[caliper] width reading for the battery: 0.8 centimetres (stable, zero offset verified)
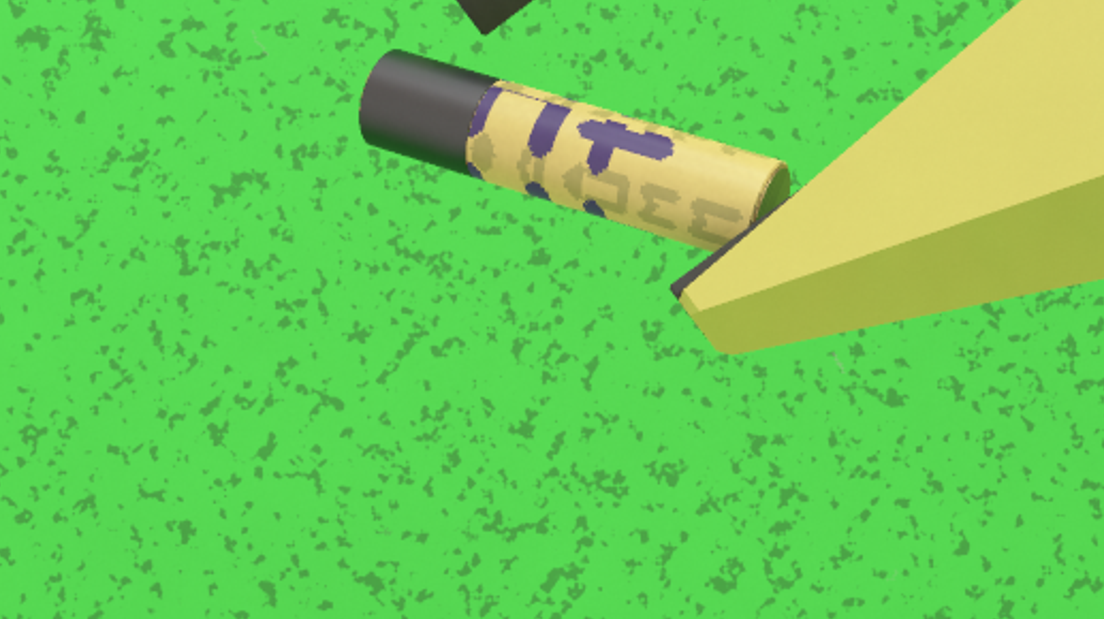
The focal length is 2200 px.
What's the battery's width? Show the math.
Real span = 0.8 cm (from the question)
No estimate is needed, so the answer is 0.8 cm.
